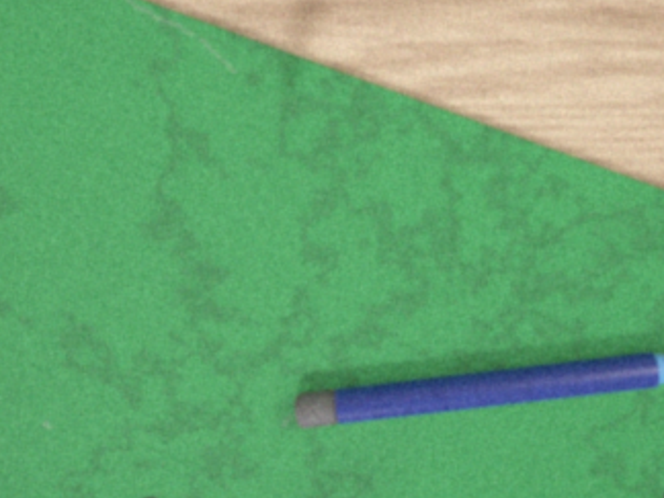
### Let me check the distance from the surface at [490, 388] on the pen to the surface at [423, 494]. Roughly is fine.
That's roughly 2 inches.

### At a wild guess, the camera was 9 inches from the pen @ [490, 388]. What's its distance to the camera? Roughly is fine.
It's about 8 inches away.

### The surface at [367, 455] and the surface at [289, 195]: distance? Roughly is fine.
Somewhere around 4 inches.

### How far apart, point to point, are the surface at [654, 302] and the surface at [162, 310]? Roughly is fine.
Looks like 6 inches.

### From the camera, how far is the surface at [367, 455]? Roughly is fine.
Around 9 inches.

